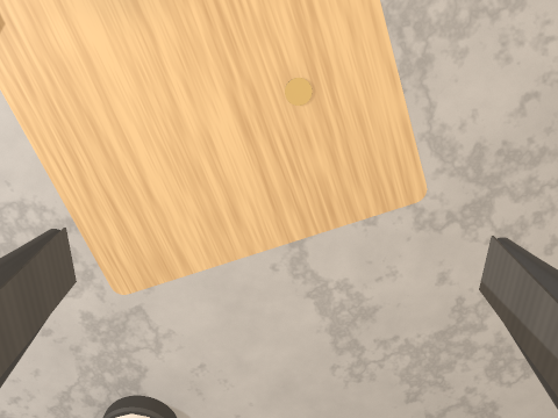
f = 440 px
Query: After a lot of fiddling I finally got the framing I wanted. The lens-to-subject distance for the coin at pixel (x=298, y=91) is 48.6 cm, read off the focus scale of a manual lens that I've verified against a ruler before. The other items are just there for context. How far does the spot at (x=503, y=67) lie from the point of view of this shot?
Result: 47.8 cm
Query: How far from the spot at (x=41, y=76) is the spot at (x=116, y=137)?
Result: 10.2 cm
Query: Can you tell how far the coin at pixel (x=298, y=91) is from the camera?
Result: 48.6 cm
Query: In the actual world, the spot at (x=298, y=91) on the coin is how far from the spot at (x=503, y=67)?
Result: 22.5 cm
